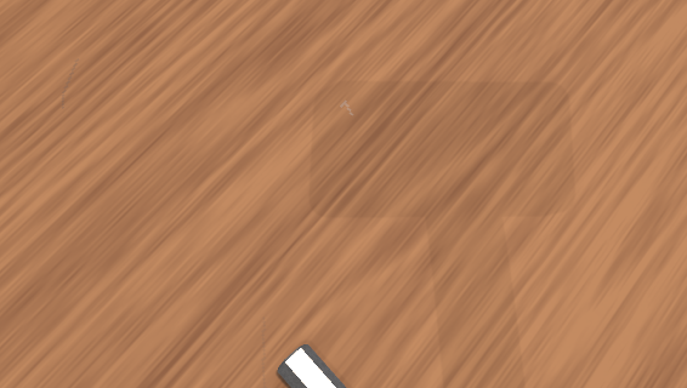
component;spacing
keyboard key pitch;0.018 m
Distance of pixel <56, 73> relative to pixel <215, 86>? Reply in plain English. The distance is about 0.038 m.
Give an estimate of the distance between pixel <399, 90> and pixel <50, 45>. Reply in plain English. Around 0.086 m.
